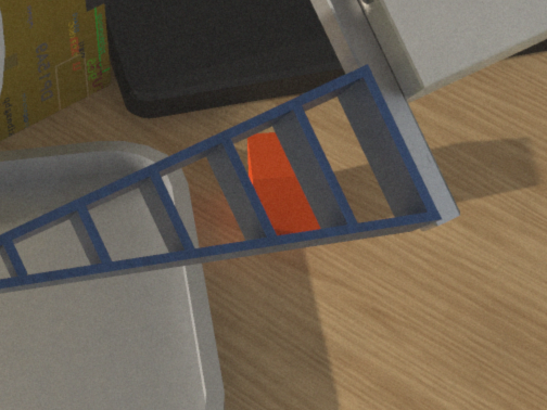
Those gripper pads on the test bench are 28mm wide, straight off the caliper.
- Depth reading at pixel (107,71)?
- 878mm
